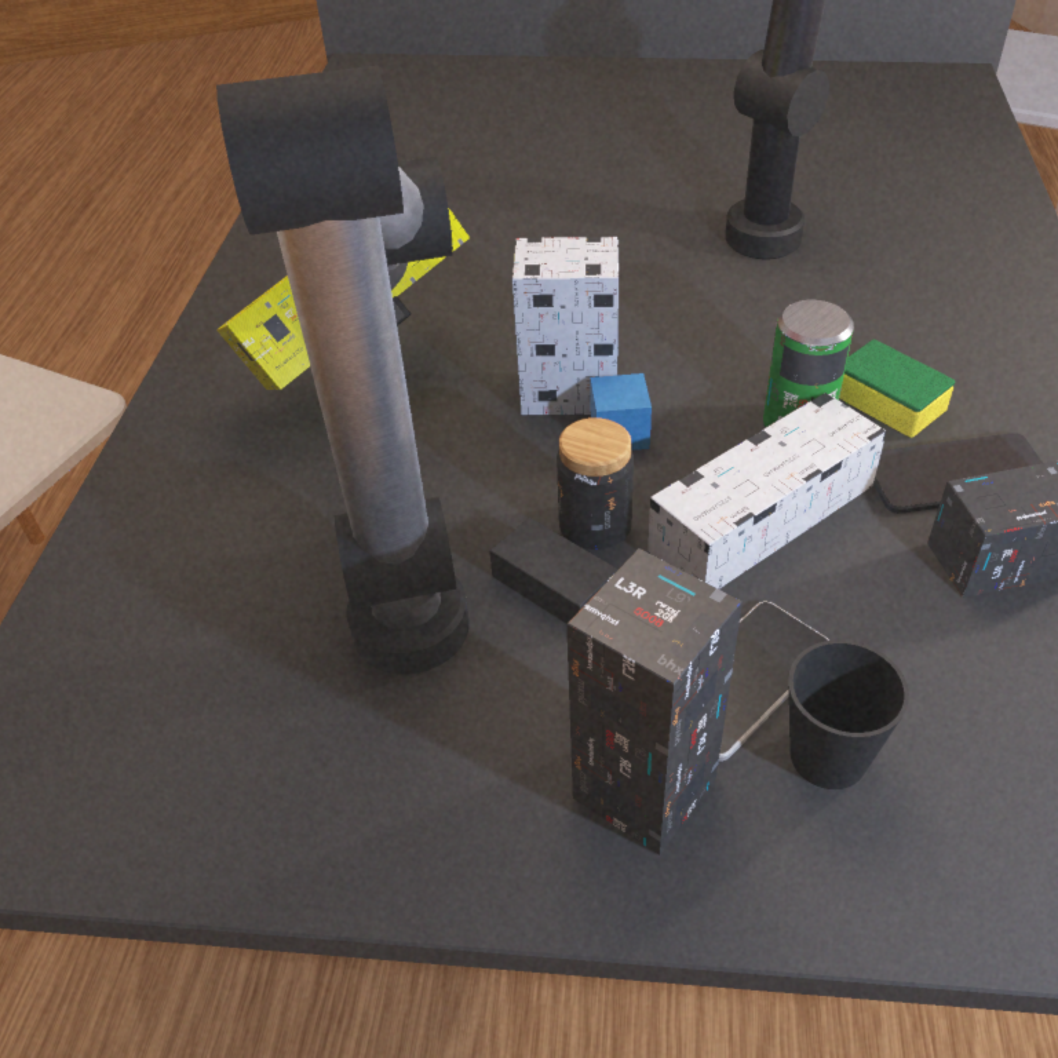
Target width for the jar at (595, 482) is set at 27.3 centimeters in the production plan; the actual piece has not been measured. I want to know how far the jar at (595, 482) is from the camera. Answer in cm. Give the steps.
Real size: about 6.0 cm
Opposite edges: (558, 483), (633, 483)
Apparent size = 633 - 558 = 75 px
Focal length: about 1070 px
Distance from the camera = focal length * real size / apparent size = 1070 * 6.0 / 75 = 85.6 cm
